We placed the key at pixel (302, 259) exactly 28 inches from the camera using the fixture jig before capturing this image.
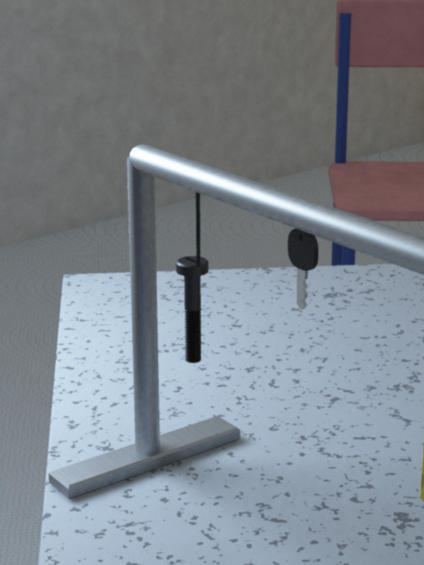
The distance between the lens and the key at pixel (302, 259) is 28 inches.
